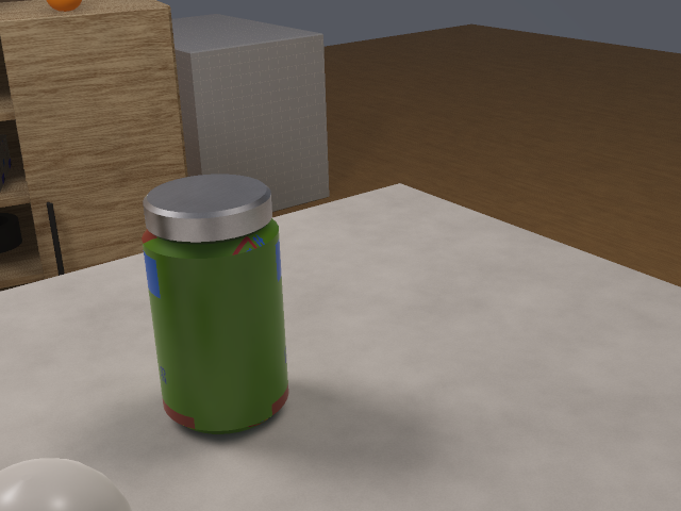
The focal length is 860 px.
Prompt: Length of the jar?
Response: ~5 inches

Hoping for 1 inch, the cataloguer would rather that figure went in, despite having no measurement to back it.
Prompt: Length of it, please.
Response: ~5 inches

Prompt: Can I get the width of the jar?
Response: ~2.4 inches

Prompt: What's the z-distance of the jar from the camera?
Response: ~15.4 inches

